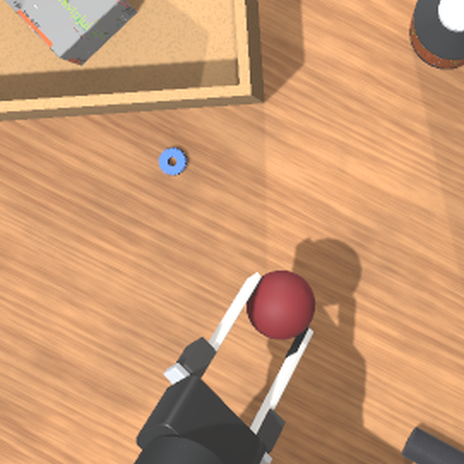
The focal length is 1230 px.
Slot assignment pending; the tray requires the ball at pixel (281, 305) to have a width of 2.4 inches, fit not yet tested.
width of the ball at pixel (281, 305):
1.8 inches
